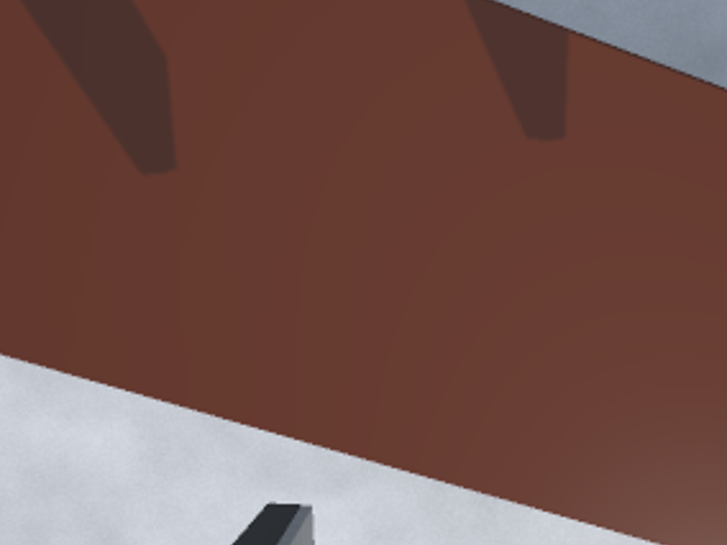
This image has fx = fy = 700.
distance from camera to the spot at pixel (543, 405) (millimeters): 157
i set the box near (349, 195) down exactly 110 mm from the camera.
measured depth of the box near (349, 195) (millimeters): 110
